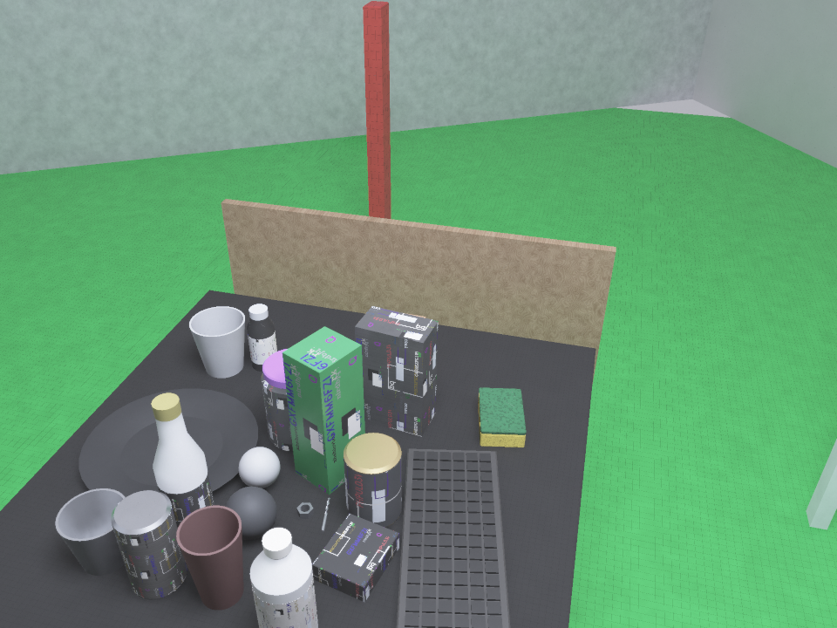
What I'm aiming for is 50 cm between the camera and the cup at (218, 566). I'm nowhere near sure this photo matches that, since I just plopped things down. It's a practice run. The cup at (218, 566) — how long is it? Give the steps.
Depth: about 86.9 cm
Edges: (208, 506), (211, 609)
Size in the image = sqrt((211 - 208)^2 + (609 - 506)^2) = 103 px
Focal length: about 740 px
True size = depth * size in the image / focal length = 86.9 * 103 / 740 = 12.1 cm
